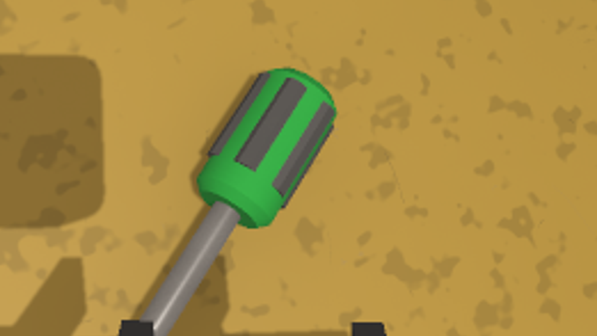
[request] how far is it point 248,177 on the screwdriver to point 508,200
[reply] 10.1 centimeters.
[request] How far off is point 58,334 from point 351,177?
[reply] 10.1 centimeters.
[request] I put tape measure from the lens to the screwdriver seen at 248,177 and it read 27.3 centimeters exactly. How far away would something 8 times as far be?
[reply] 218.4 centimeters.
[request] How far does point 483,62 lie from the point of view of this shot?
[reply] 33.5 centimeters.
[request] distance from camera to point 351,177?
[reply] 31.2 centimeters.
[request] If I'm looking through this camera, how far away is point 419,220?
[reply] 31.7 centimeters.
